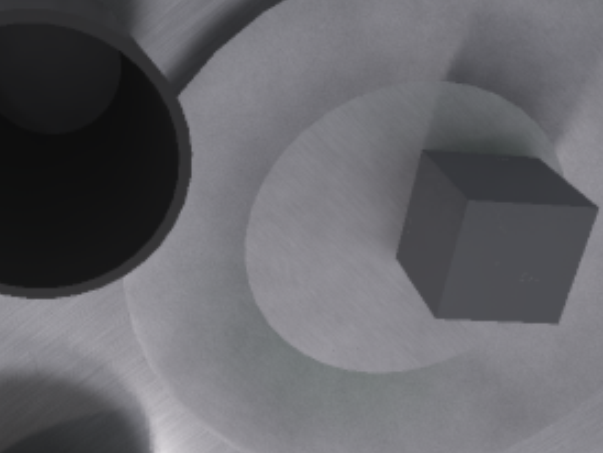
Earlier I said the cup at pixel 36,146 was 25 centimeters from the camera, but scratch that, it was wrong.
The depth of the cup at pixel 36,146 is 27 centimeters.
